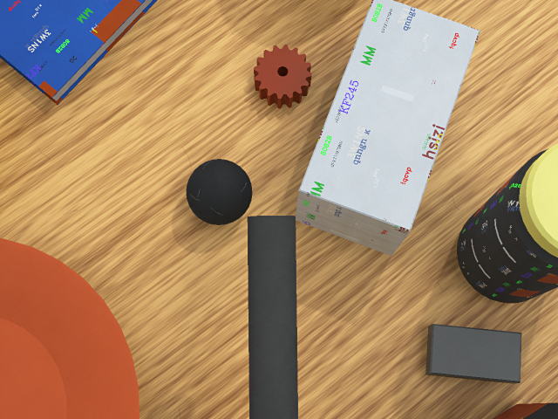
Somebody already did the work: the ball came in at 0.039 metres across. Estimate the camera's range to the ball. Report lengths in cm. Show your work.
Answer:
True size = 3.9 cm (as stated)
Edges: (186, 192), (251, 192)
Size in the image = 251 - 186 = 65 px
Focal length ≈ 830 px
Distance from the camera = focal length · true size / size in the image = 830 · 3.9 / 65 = 49.8 cm
